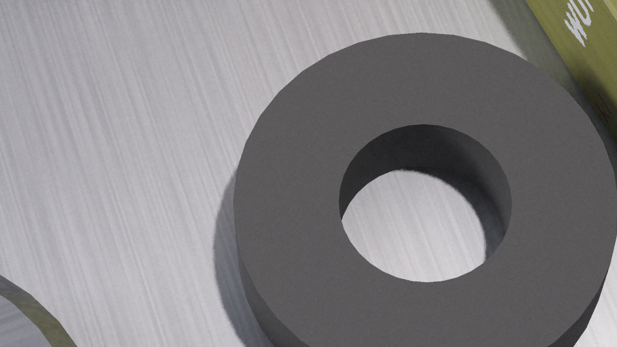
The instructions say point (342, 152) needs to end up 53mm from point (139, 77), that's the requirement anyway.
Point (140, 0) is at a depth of 432mm.
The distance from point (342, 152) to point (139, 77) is 52mm.
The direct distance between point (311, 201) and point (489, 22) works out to 63mm.
